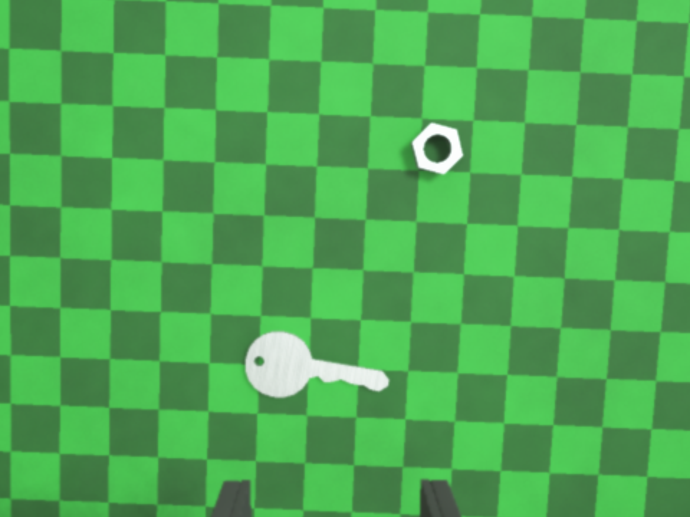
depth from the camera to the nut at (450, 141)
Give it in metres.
The distance between the lens and the nut at (450, 141) is 0.29 m.
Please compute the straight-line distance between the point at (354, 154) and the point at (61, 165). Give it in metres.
A straight line from the point at (354, 154) to the point at (61, 165) would be 0.109 m long.
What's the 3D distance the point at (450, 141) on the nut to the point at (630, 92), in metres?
Measured point to point, the point at (450, 141) on the nut and the point at (630, 92) are 0.07 m apart.
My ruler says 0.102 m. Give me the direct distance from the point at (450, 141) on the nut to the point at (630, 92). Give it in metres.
Straight-line distance, the point at (450, 141) on the nut to the point at (630, 92): 0.102 m.
